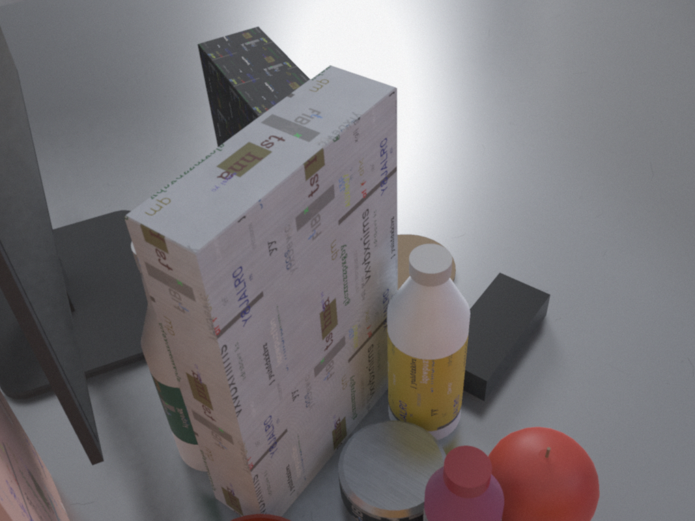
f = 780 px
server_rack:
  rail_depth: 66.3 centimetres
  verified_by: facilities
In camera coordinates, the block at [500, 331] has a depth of 69.4 centimetres.
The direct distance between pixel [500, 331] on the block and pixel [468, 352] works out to 3.9 centimetres.
